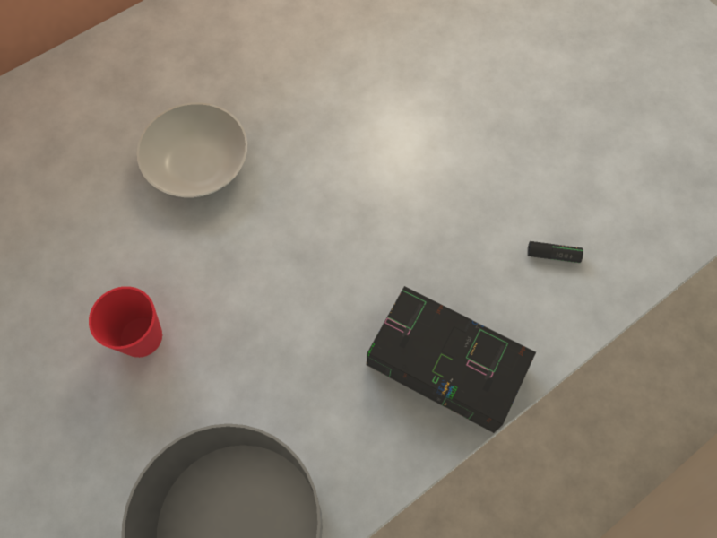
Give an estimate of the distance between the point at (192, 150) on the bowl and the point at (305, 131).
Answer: 165 mm
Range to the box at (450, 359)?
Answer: 823 mm
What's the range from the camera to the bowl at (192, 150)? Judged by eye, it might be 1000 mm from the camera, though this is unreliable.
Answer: 996 mm
